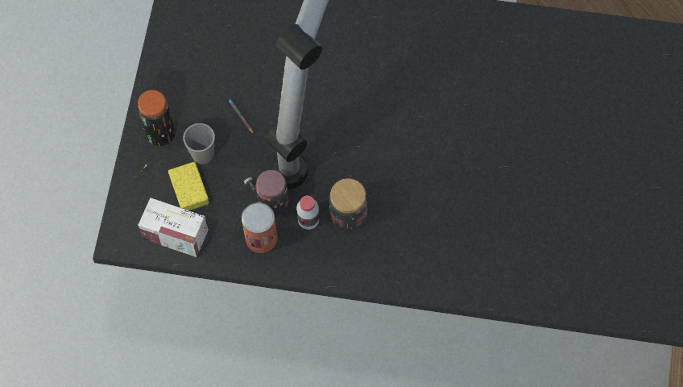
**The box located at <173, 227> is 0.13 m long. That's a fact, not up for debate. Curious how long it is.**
0.13 m.

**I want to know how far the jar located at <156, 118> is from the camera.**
2.96 m.

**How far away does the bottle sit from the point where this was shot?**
2.93 m.

